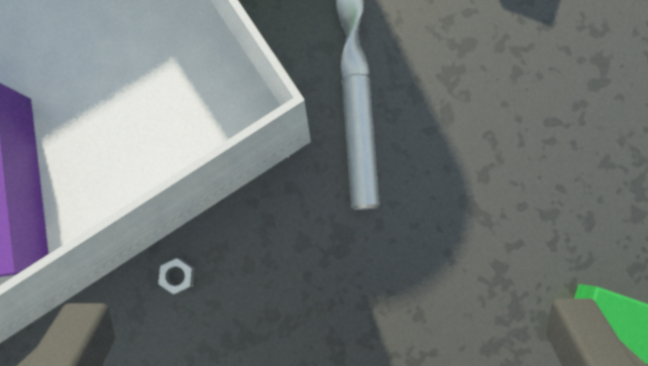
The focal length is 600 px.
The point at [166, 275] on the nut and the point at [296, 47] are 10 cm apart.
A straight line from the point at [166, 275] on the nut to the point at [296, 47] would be 10 cm long.
